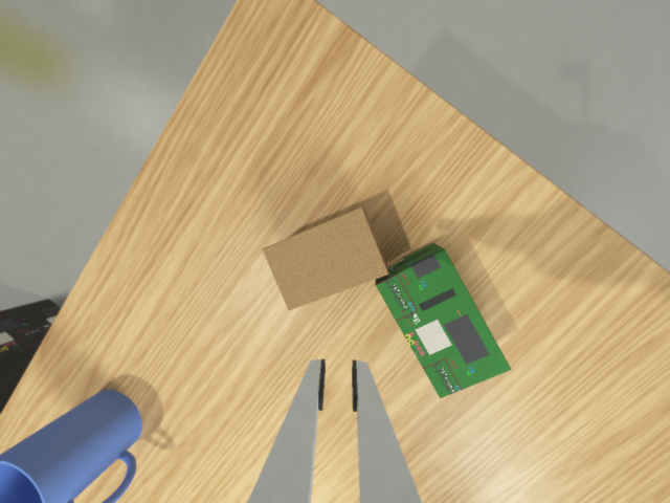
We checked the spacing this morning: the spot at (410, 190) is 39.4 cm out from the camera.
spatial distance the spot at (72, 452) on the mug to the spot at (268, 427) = 28.1 cm
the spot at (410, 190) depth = 39.4 cm
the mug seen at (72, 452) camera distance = 41.5 cm
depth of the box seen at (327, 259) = 35.1 cm
